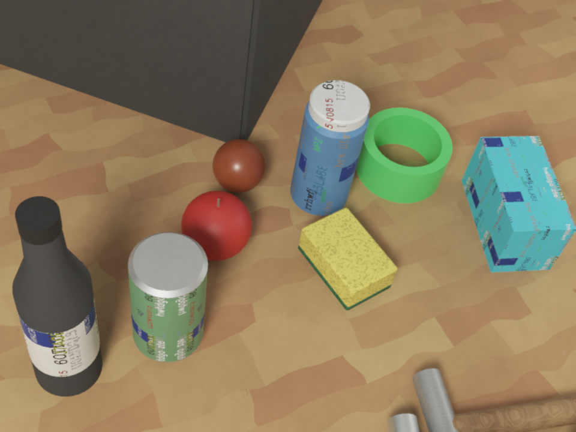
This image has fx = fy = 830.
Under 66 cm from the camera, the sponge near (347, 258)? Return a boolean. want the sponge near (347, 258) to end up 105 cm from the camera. false
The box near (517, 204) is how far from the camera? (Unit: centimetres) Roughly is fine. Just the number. 84
